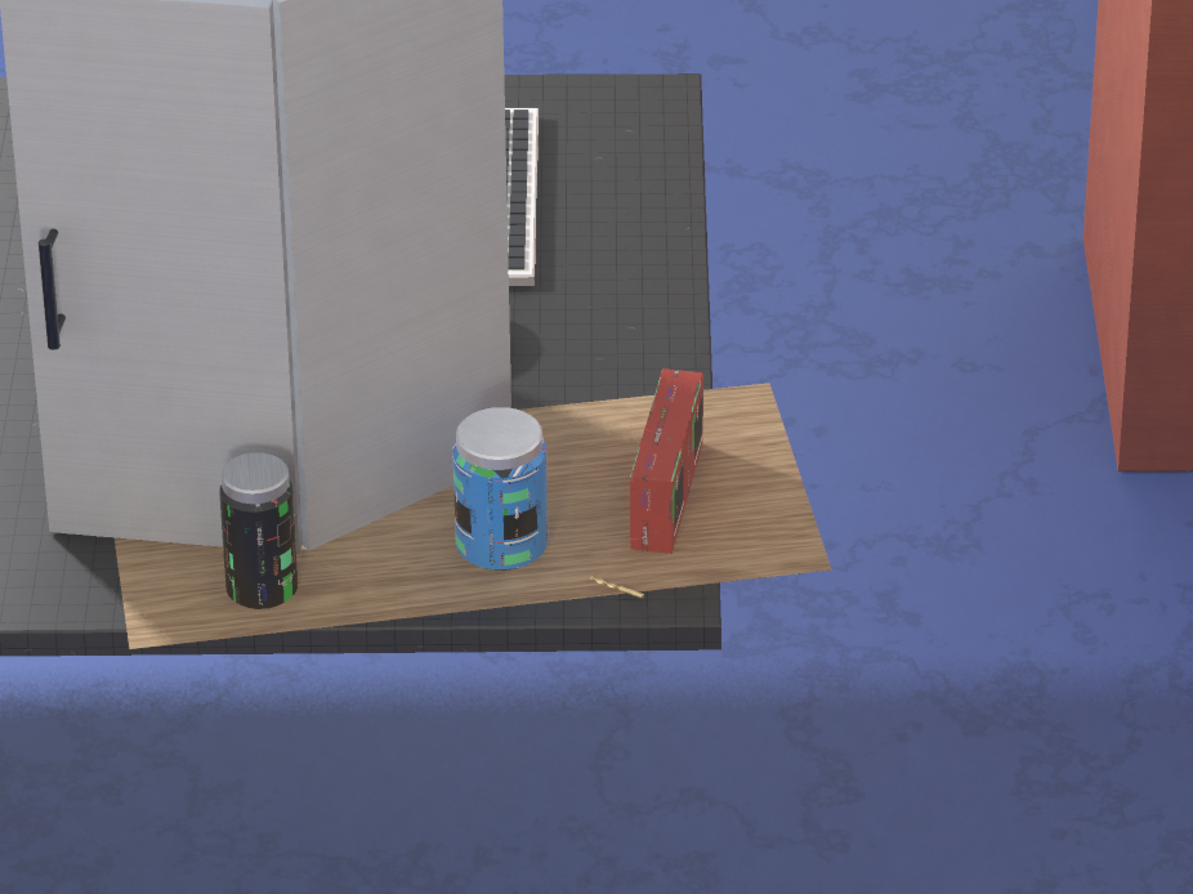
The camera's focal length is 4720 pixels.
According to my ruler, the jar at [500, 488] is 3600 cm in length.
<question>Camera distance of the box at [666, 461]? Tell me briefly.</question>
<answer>Approximately 423 cm.</answer>
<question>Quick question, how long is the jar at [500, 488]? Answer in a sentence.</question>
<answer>About 15 cm, going by the photo. Is 3600 cm a typo?</answer>
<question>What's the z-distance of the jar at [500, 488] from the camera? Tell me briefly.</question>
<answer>417 cm or so.</answer>
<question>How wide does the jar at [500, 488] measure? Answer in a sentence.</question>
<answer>It's about 8 cm across.</answer>
